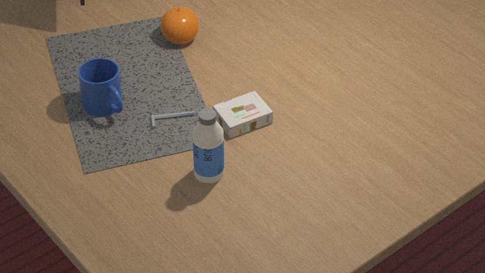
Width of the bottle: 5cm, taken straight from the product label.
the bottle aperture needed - 5cm
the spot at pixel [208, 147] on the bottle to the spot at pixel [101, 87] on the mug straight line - 25cm
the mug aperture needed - 7cm
